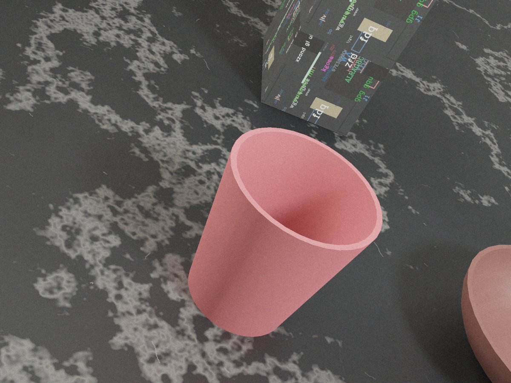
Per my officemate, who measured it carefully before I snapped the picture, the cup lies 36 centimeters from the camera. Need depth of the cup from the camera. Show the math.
Depth = 36.0 cm, as given
No estimate is needed, so the answer is 36.0 cm.
